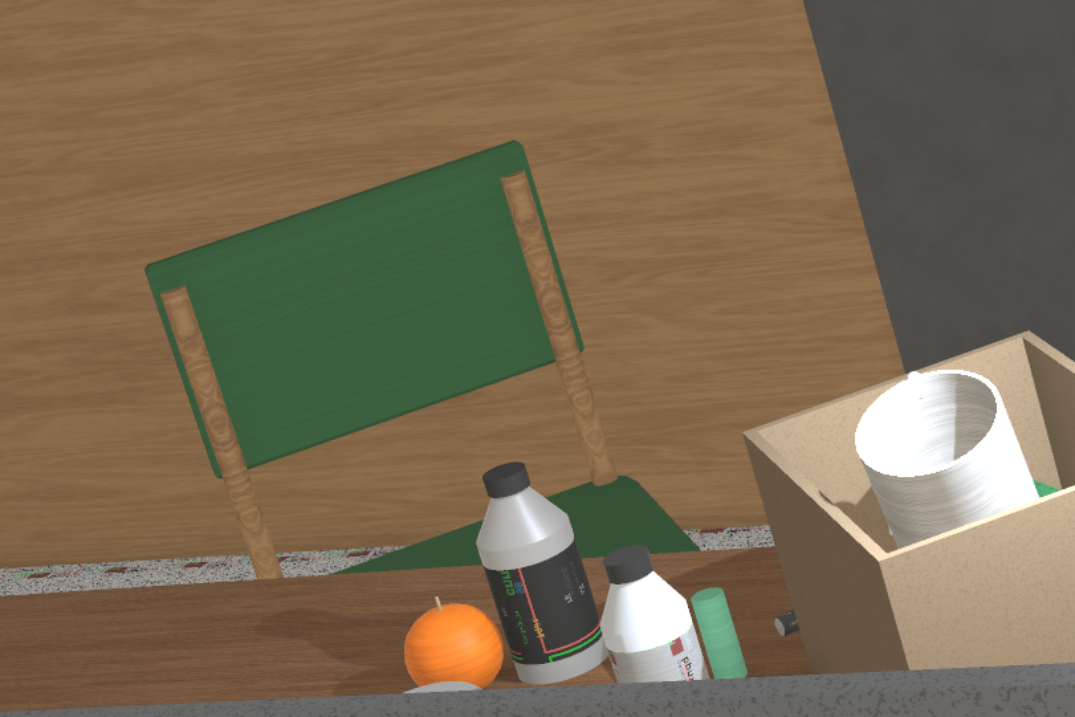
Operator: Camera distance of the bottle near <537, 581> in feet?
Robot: 9.2 ft
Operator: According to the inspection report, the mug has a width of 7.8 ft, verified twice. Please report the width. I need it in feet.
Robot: I think there's been a mix-up: it looks like 0.3 ft, not 7.8 ft.
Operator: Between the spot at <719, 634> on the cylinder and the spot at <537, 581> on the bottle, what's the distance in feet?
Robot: 0.5 ft
